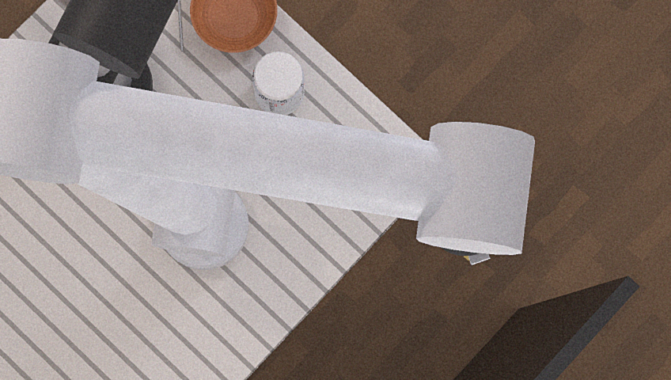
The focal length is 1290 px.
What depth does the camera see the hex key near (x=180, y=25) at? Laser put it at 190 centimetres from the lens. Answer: 190 centimetres.
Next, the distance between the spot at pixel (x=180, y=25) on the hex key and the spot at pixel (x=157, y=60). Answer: Around 6.2 centimetres.
